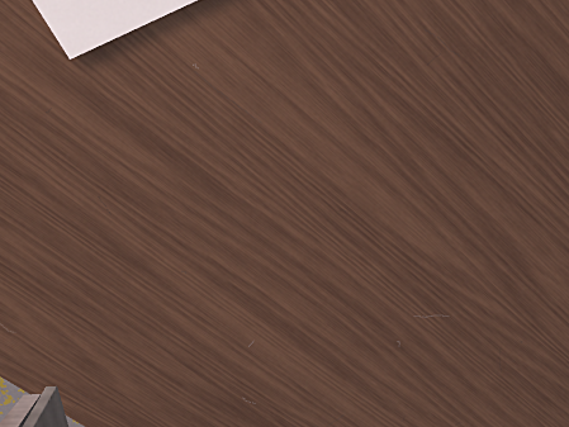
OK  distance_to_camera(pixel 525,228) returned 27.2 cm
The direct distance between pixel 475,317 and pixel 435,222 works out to 5.6 cm.
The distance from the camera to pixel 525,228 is 27.2 cm.
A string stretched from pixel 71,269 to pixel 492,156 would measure 19.3 cm.
